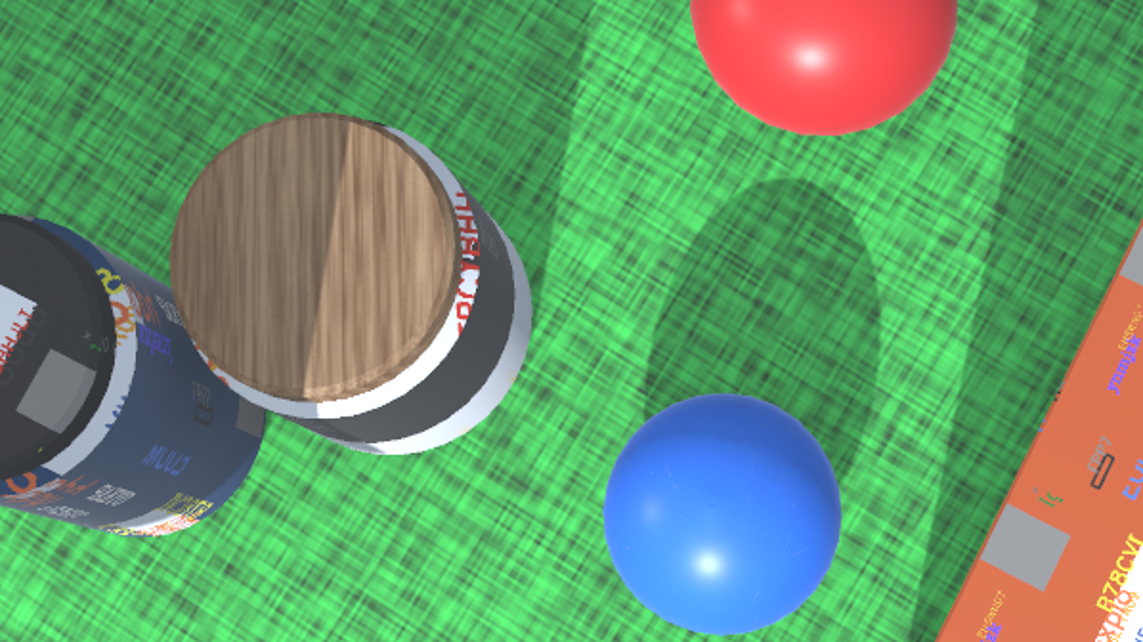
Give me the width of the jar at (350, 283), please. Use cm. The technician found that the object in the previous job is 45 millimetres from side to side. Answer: 7.9
